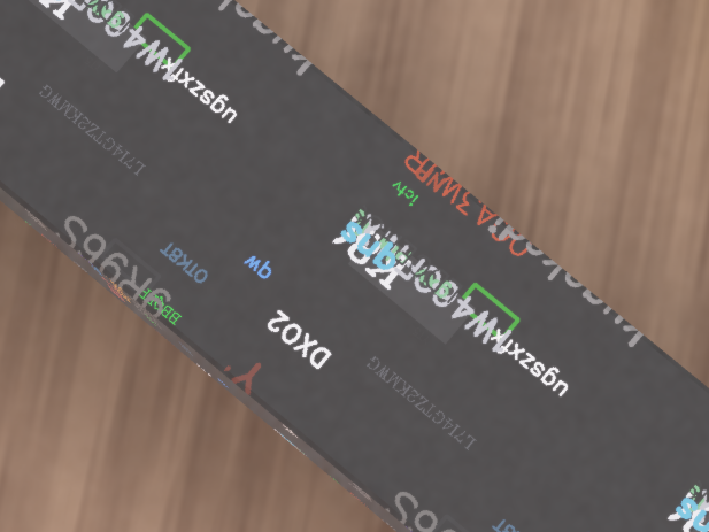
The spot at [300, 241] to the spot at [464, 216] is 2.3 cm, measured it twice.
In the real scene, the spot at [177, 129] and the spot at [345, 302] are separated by 3.4 cm, point to point.
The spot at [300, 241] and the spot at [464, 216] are 2.3 cm apart.
